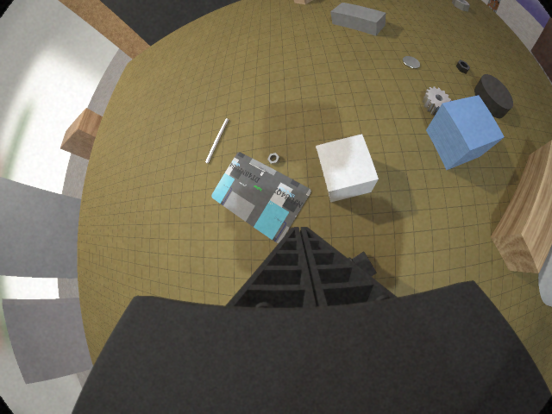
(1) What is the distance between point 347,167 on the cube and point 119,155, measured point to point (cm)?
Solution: About 36 cm.
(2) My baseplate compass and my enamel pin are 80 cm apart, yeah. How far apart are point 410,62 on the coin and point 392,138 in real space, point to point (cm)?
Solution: About 11 cm.
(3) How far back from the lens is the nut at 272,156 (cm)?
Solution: About 19 cm.
